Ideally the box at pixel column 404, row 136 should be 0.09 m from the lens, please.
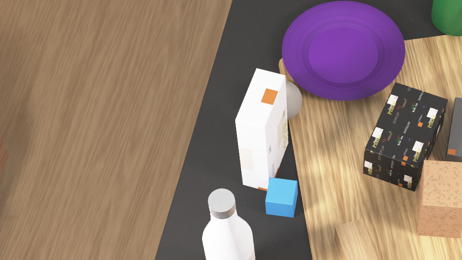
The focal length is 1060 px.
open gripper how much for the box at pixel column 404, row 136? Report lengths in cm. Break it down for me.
Distance from the camera ~ 141.3 cm
Opposite edges: (376, 124), (432, 148)
Span in the image = sqrt((432 - 376)**2 + (148 - 124)**2) = 61 px
Physical span = distance from the camera * span in the image / focal length = 141.3 * 61 / 1060 = 8.1 cm
